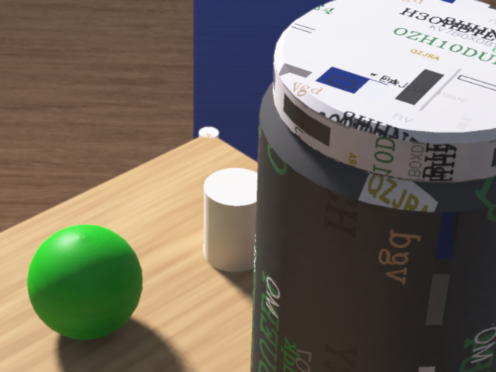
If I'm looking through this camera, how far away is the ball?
0.398 metres
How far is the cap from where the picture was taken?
0.441 metres
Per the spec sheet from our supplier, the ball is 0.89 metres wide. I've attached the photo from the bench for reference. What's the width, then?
That 0.89 metres doesn't fit this picture. I'd estimate 0.039 metres.
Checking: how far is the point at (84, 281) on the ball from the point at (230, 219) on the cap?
0.067 metres
